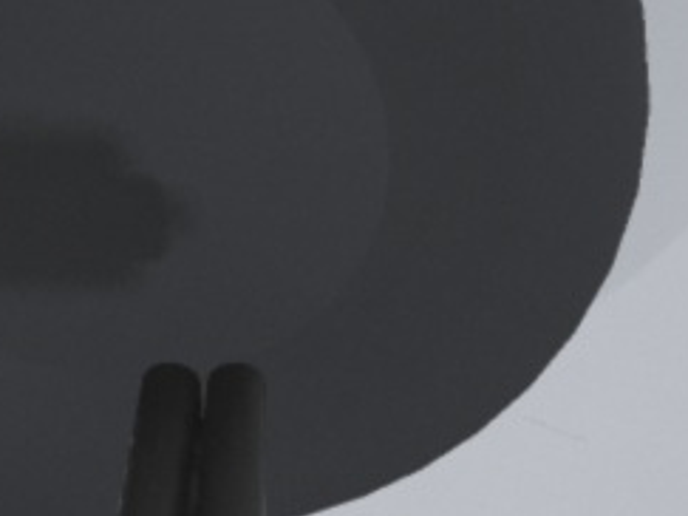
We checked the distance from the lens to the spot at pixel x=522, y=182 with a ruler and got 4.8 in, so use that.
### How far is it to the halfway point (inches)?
2.4

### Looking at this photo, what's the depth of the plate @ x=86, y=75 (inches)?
4.5

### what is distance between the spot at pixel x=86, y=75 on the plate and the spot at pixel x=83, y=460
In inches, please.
3.2

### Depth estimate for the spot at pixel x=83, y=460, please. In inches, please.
6.1

